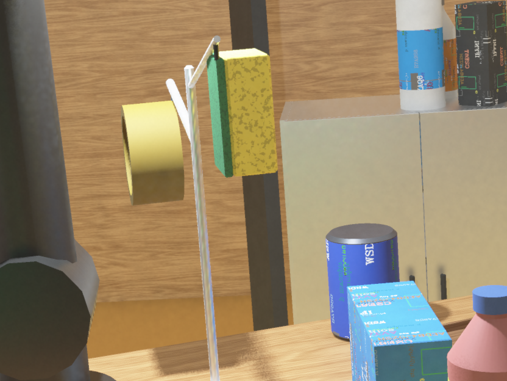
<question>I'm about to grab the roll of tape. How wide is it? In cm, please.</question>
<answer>~5.3 centimetres.</answer>
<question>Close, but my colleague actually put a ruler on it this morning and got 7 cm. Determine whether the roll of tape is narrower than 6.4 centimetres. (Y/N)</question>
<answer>N.</answer>
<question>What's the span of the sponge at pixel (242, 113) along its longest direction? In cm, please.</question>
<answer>~11.8 centimetres.</answer>
